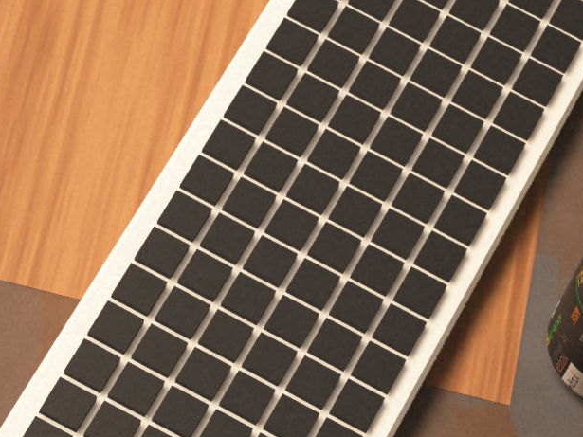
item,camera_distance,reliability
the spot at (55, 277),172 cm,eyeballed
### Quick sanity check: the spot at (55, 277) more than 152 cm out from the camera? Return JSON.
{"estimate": false}

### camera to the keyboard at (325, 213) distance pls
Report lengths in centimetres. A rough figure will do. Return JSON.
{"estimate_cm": 122}

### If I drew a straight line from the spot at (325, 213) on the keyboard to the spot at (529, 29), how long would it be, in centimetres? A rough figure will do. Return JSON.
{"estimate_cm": 13}

